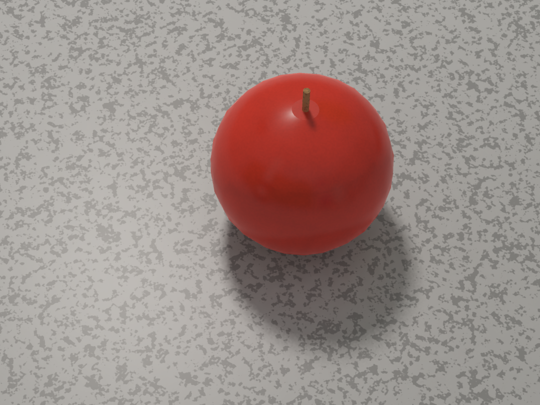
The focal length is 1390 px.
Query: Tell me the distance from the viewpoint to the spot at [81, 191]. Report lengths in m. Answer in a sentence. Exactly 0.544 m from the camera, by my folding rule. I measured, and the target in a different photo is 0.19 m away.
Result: That's 0.544 m.
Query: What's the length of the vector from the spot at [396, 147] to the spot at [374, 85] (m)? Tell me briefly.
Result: Straight line: 0.034 m.
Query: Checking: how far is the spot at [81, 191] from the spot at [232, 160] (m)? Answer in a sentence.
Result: I get 0.08 m.
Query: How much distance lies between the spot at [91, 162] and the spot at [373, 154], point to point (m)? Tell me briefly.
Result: Straight line: 0.123 m.
